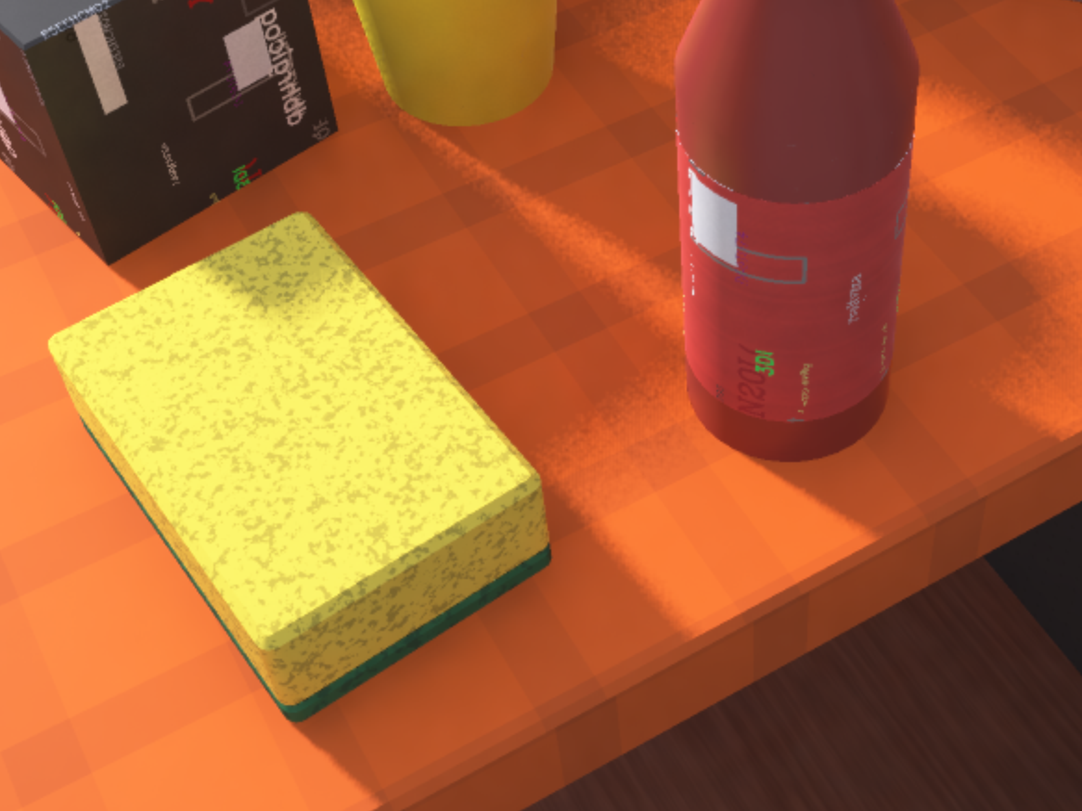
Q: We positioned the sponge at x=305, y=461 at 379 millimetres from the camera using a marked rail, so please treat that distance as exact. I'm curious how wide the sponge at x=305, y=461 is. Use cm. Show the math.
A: Depth ~ 37.9 cm (your figure)
Edge pixels: (165, 544), (435, 357)
Size in pixels = sqrt((435 - 165)**2 + (544 - 357)**2) = 328 px
Focal length ~ 1830 px
Real size = depth * size in pixels / focal length = 37.9 * 328 / 1830 = 6.8 cm
